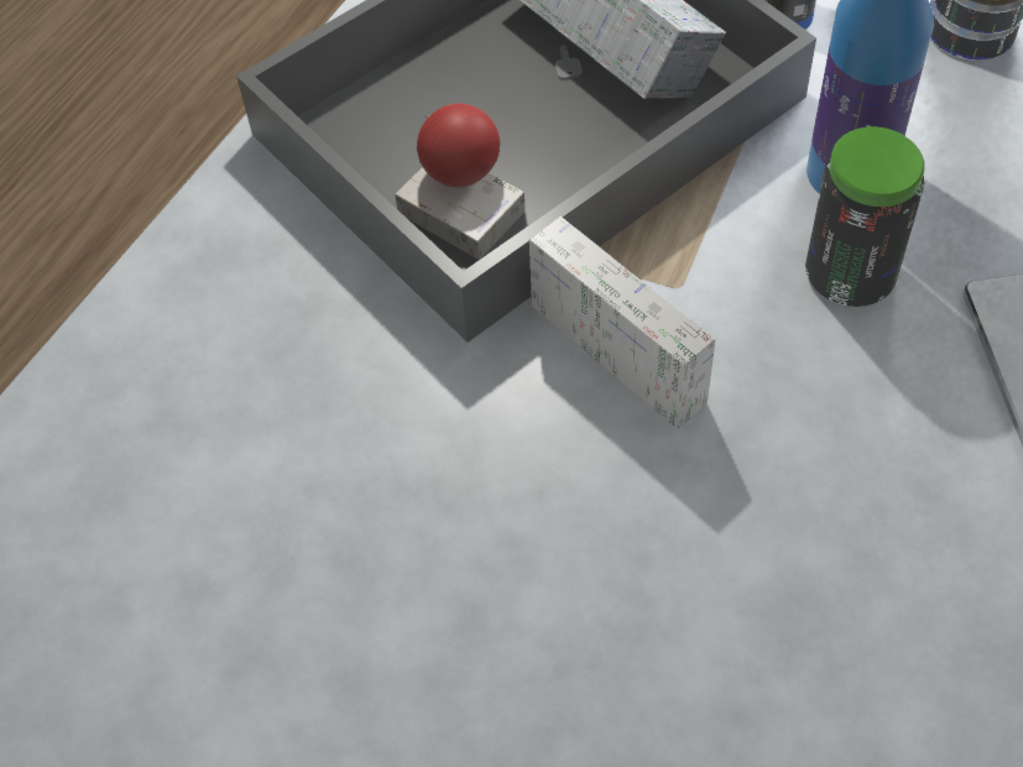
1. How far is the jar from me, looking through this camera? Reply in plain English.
About 111.9 cm.
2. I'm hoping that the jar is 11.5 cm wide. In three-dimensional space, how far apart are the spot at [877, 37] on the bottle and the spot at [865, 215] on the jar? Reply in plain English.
I get 13.6 cm.
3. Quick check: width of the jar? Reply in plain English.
Probably around 7.4 cm.
